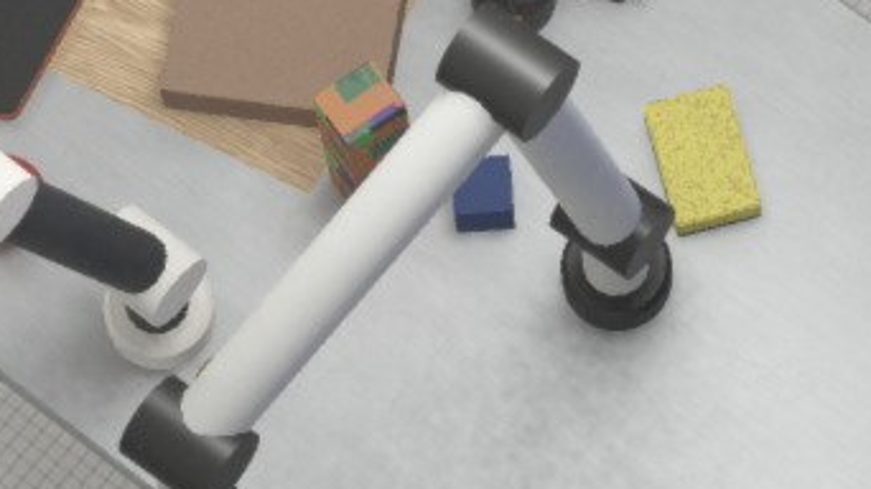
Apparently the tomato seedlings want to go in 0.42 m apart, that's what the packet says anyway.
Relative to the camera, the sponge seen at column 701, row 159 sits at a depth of 3.9 m.
